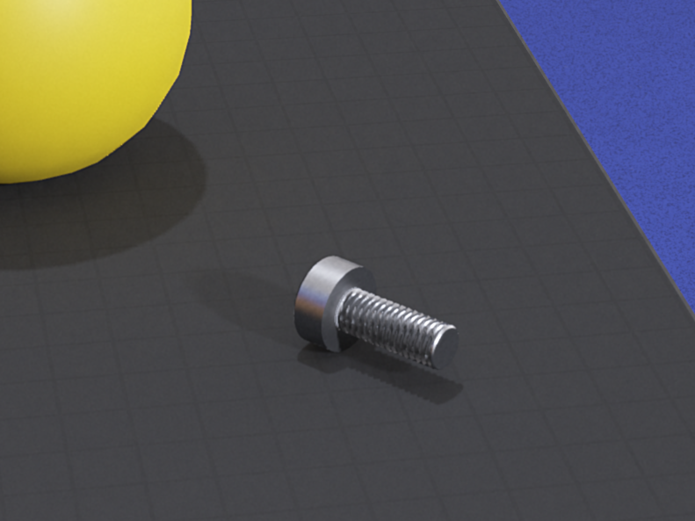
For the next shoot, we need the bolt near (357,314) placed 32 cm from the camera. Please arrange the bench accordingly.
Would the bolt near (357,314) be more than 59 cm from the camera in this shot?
nope
